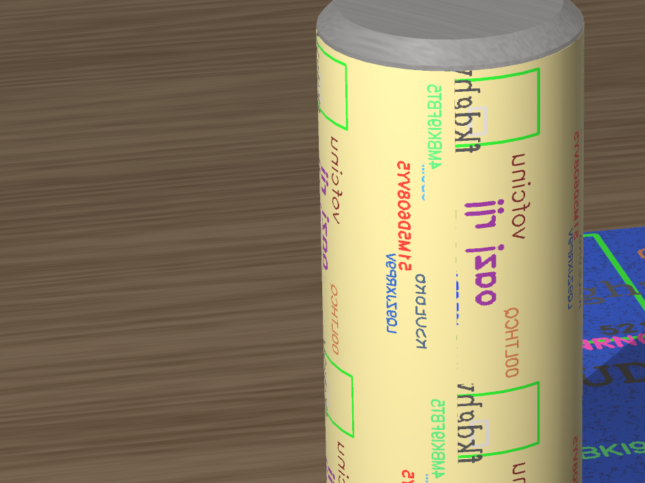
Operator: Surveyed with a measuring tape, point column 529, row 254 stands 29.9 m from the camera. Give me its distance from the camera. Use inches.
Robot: That 29.9 m doesn't fit this picture. I'd estimate 29.9 in.
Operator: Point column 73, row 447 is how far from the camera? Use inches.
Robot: about 98.6 in
